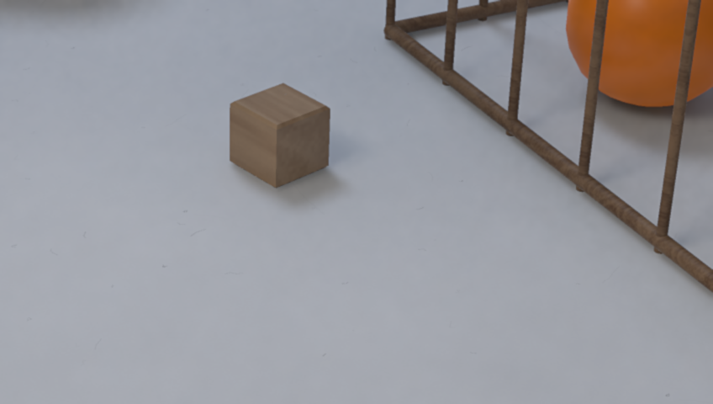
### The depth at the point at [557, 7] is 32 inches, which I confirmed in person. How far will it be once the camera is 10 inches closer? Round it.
22 inches

